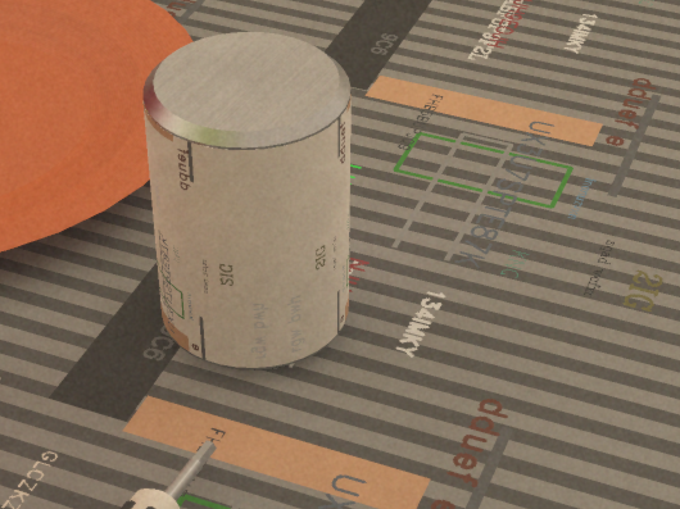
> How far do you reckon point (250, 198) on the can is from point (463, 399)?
about 4.6 in
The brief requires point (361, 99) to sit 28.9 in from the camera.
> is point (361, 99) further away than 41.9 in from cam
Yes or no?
no
